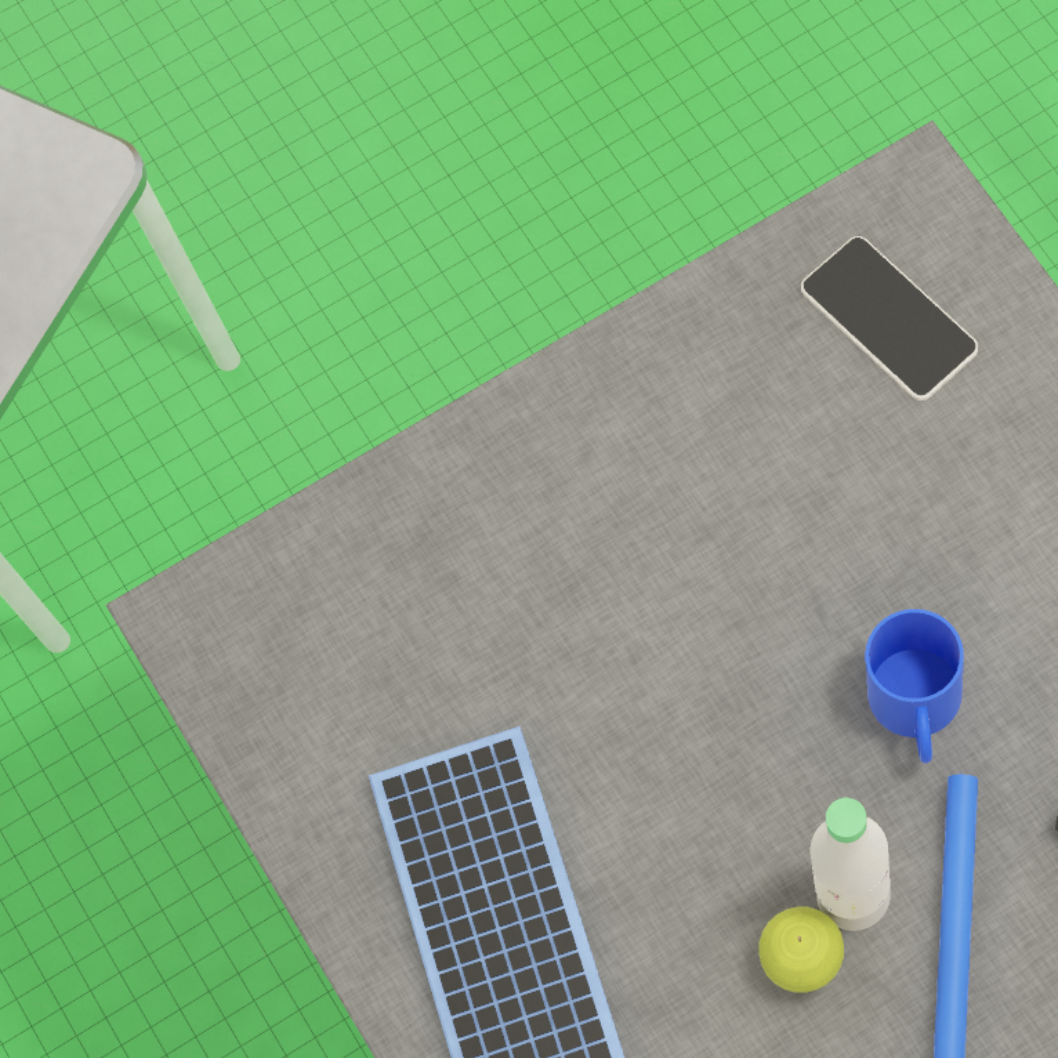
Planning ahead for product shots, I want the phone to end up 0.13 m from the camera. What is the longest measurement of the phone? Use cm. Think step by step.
Distance: about 251.7 cm
Endpoints: (828, 260), (952, 376)
Size in pixels = sqrt((952 - 828)^2 + (376 - 260)^2) = 170 px
Focal length: about 2890 px
True size = distance * size in pixels / focal length = 251.7 * 170 / 2890 = 14.8 cm
